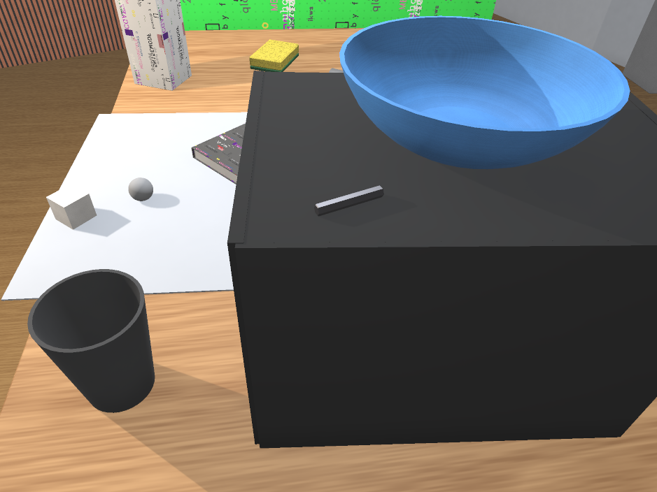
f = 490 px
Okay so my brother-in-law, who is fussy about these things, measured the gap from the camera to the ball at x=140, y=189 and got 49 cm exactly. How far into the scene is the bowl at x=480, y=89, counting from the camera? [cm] 29.9 cm
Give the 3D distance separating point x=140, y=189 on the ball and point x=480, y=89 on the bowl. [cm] 34 cm
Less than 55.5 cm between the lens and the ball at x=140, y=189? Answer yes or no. yes
